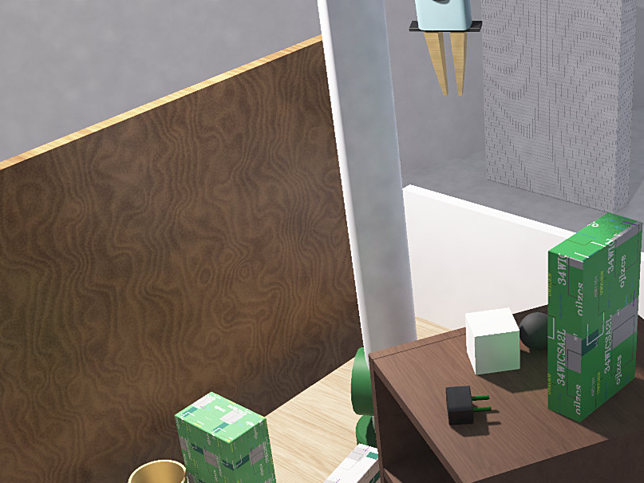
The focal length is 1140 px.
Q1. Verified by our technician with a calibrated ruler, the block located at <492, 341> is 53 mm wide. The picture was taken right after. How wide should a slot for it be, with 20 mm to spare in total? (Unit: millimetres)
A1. 73 mm

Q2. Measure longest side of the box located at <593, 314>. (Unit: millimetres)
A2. 188 mm

